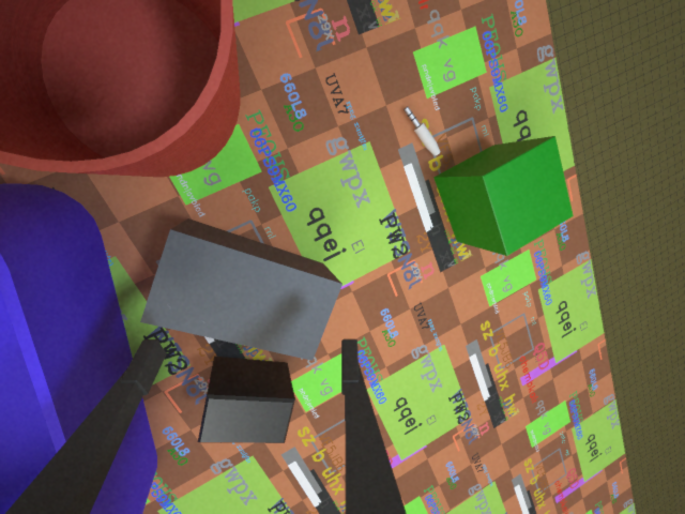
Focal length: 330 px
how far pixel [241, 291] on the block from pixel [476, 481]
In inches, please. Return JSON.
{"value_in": 11.2}
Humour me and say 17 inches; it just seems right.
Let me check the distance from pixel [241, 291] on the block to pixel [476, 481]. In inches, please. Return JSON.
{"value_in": 11.2}
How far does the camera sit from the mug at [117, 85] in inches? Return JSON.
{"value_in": 6.3}
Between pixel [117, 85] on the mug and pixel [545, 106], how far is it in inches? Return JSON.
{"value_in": 10.3}
